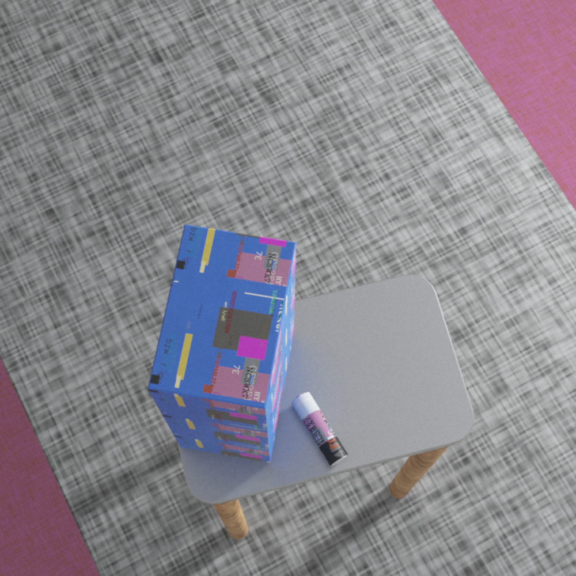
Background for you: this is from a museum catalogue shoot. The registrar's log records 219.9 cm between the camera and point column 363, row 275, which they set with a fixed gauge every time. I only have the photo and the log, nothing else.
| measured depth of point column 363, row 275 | 219.9 cm |
